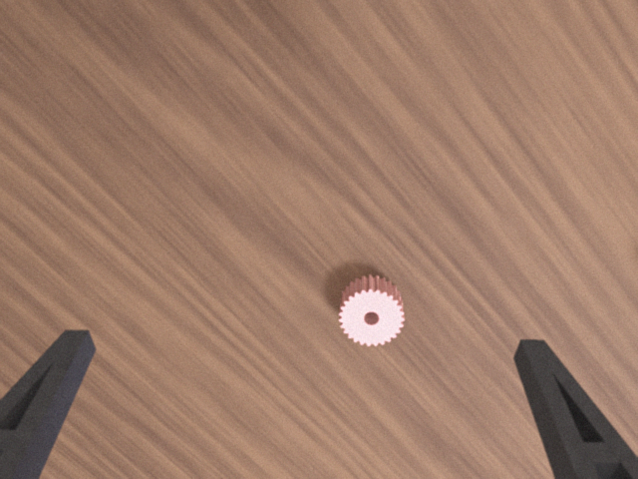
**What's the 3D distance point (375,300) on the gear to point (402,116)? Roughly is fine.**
3in

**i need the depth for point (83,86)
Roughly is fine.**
7in

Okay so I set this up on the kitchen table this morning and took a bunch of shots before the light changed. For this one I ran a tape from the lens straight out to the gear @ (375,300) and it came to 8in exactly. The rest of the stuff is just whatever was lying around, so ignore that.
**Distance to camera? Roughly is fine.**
8in

